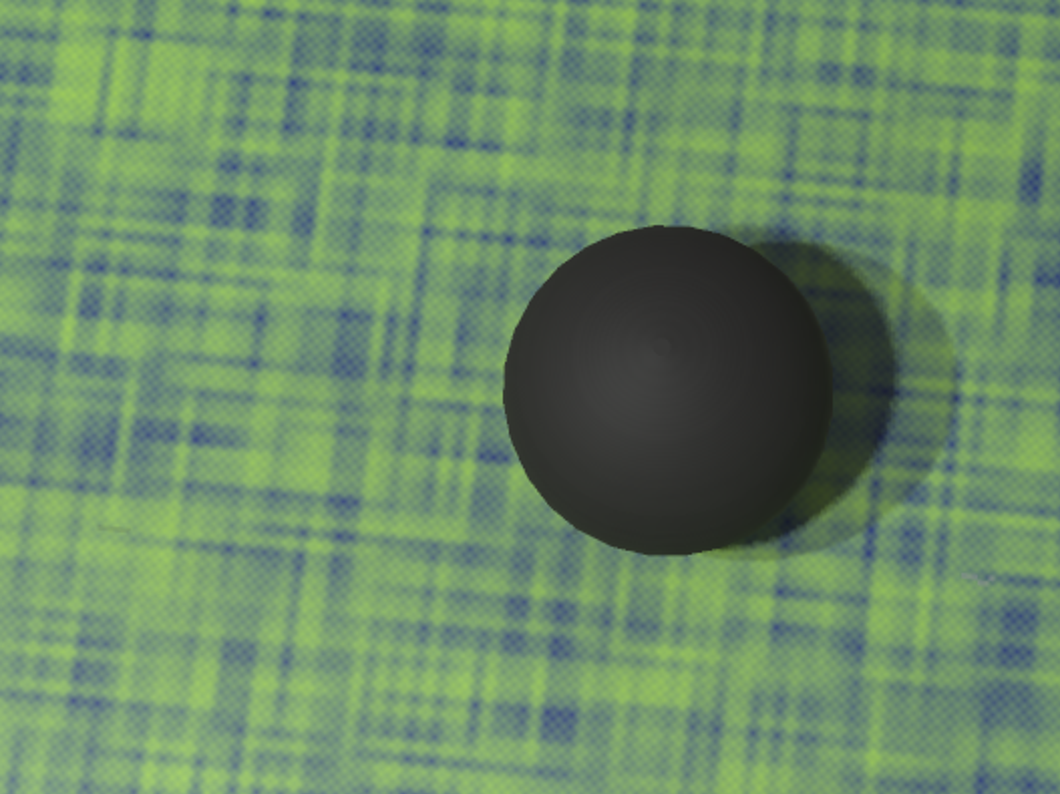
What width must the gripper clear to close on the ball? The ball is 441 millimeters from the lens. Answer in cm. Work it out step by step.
Depth ≈ 44.1 cm (given)
Endpoints: (503, 390), (831, 390)
Size in pixels = 831 − 503 = 328 px
Focal length ≈ 3360 px
Real size = depth × size in pixels / focal length = 44.1 × 328 / 3360 = 4.3 cm
